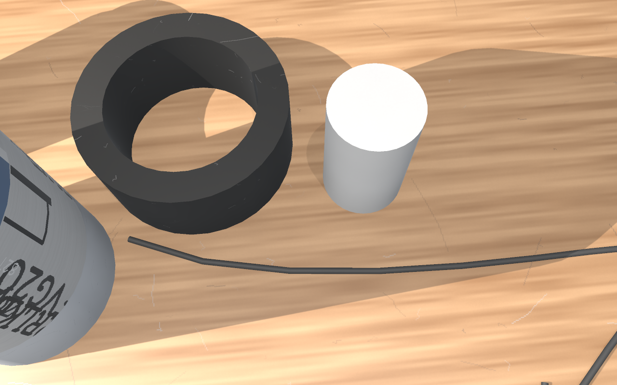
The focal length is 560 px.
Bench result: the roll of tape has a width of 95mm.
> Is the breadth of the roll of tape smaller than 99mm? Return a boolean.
True
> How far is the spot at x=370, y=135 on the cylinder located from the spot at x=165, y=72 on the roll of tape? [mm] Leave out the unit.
123
